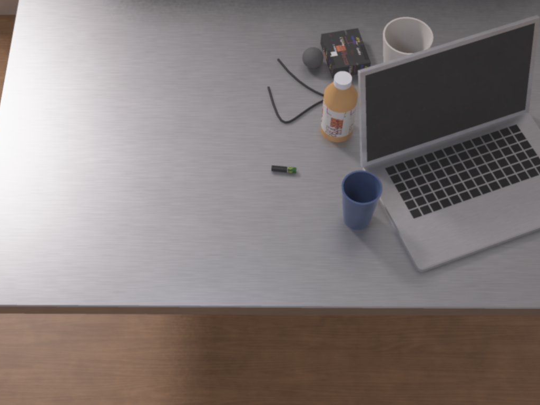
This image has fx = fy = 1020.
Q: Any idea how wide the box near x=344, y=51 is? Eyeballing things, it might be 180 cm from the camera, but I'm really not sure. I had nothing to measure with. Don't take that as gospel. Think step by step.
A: Distance from the camera ≈ 190.4 cm
Endpoints: (326, 58), (364, 45)
Size in the image = √((364 − 326)² + (58 − 45)²) = 40 px
True size = distance from the camera × size in the image ÷ focal length = 190.4 × 40 ÷ 1020 = 7.5 cm
